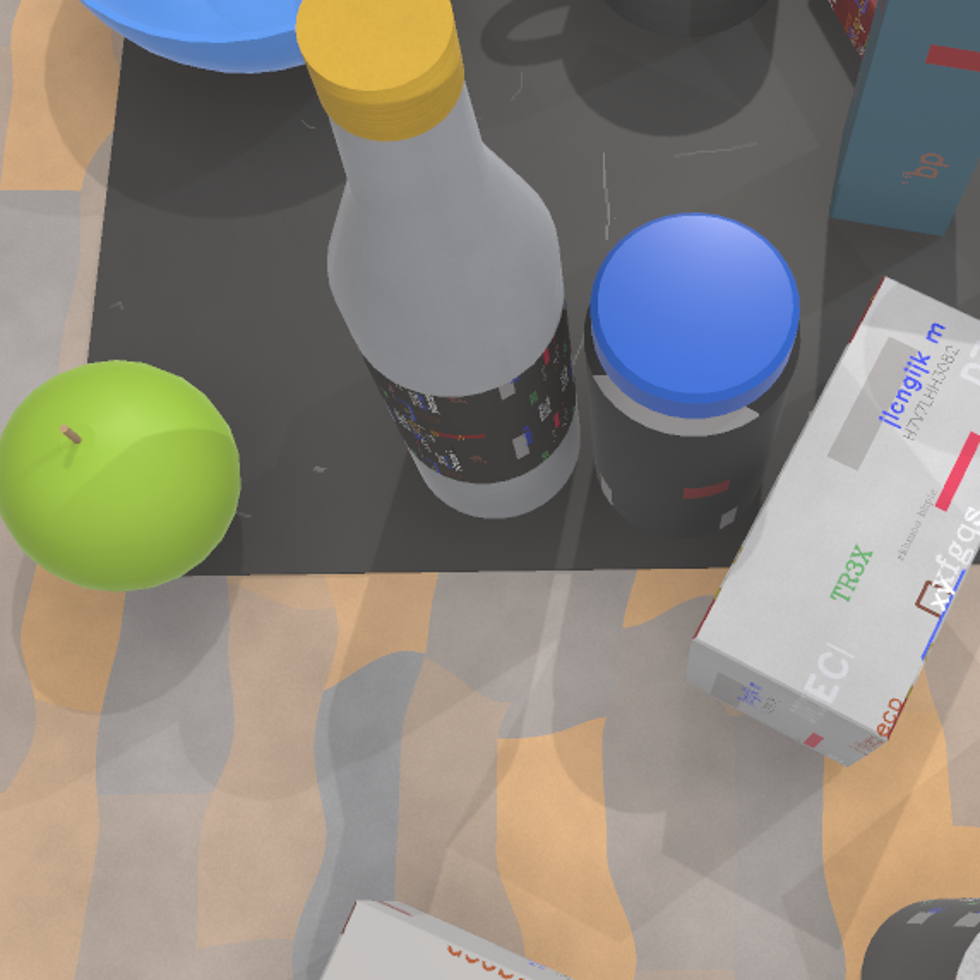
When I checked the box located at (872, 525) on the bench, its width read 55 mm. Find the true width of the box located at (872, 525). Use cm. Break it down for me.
Physical size ~ 5.5 cm (from the question)
No estimate is needed, so the answer is 5.5 cm.
